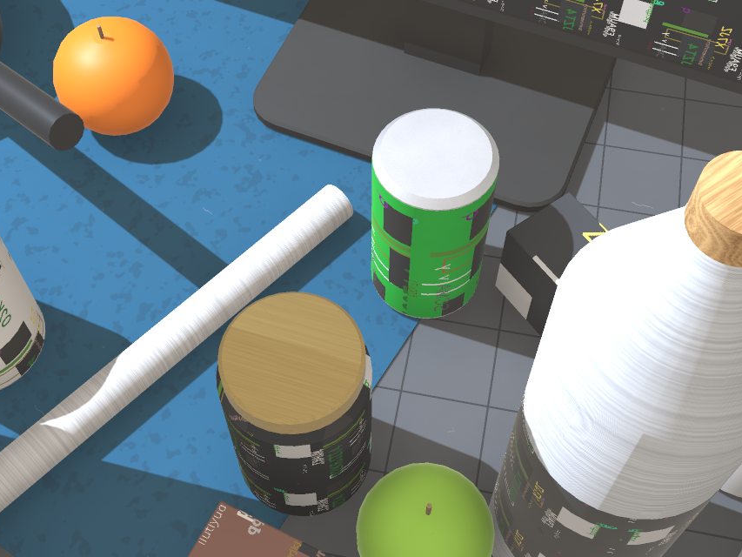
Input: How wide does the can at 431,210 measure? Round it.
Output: 0.06 m.
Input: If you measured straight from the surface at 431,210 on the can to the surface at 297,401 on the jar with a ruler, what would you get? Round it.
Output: 0.13 m.
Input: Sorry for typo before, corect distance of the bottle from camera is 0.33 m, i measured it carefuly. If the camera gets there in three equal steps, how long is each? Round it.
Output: 0.11 m.
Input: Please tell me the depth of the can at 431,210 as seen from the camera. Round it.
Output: 0.52 m.
